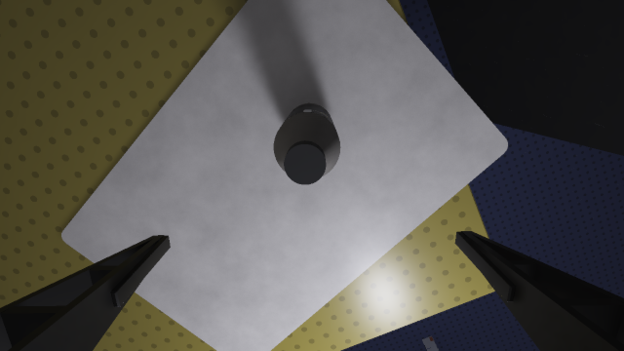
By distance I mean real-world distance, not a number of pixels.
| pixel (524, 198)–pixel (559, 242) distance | 0.289 metres |
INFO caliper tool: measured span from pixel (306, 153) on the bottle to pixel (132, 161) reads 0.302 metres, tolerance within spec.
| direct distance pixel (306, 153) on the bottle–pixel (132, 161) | 0.302 metres |
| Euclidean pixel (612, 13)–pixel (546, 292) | 0.681 metres |
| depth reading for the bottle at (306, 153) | 0.22 metres |
